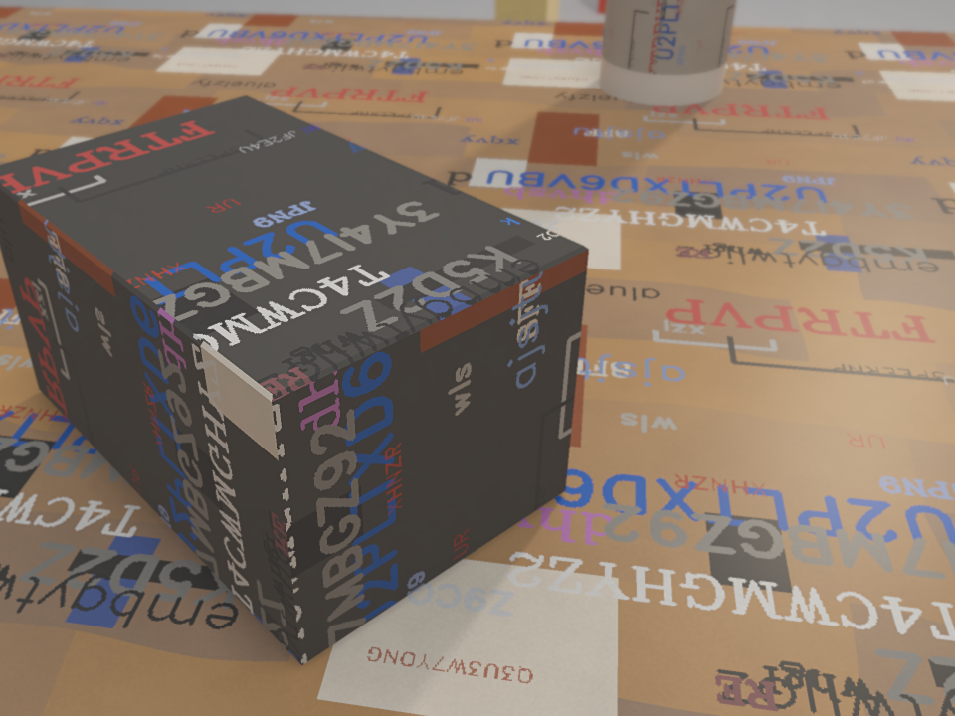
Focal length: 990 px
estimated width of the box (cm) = 14.5
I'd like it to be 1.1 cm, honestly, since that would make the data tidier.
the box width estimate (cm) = 14.5
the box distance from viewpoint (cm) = 17.6
